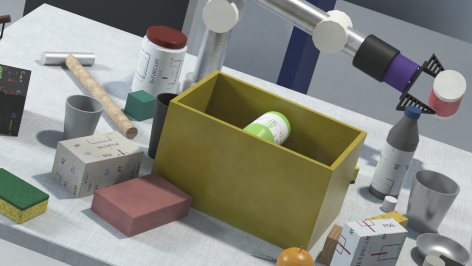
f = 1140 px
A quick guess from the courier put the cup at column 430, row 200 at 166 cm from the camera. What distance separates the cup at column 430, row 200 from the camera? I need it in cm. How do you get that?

True size ≈ 7.6 cm
Edges: (410, 193), (447, 211)
Size in the image = √((447 − 410)² + (211 − 193)²) = 41 px
Distance = focal length × true size / size in the image = 1140 × 7.6 / 41 = 211.3 cm
